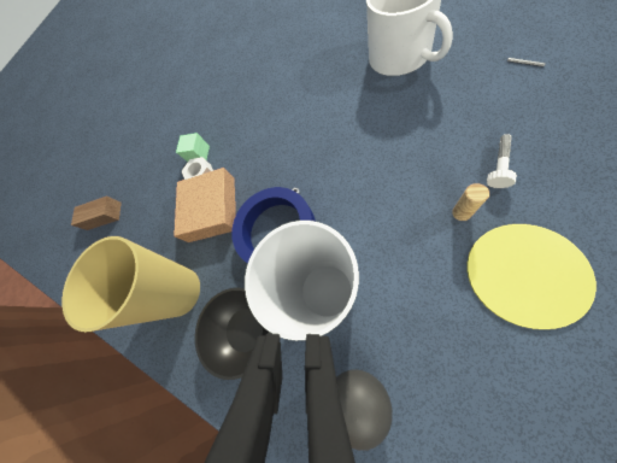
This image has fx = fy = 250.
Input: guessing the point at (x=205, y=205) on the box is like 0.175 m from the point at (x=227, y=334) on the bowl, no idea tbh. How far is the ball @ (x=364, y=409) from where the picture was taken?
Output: 0.192 m
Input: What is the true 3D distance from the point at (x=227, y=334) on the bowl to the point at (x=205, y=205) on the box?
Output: 0.166 m
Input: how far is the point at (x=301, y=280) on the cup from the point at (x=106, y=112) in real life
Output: 0.571 m
